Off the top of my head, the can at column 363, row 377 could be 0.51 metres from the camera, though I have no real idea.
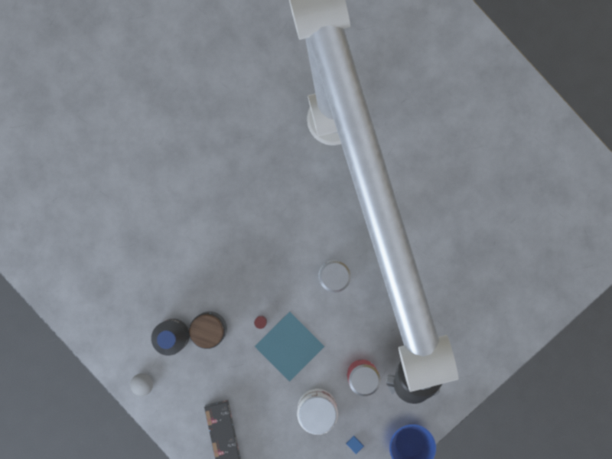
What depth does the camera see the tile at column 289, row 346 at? It's roughly 2.84 metres from the lens.
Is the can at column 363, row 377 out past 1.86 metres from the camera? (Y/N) Y
